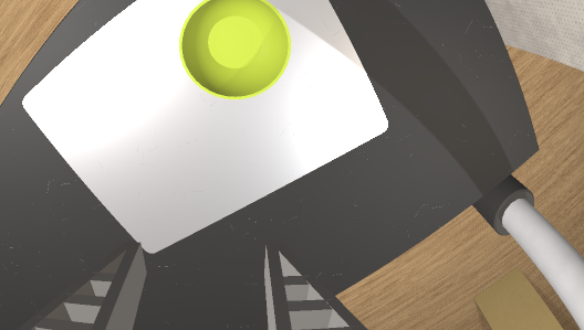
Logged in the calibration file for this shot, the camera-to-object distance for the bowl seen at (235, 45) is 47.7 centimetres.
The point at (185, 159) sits 54.6 centimetres from the camera.
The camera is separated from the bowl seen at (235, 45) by 47.7 centimetres.
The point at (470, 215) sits 207.5 centimetres from the camera.
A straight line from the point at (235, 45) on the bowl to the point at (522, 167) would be 216 centimetres long.
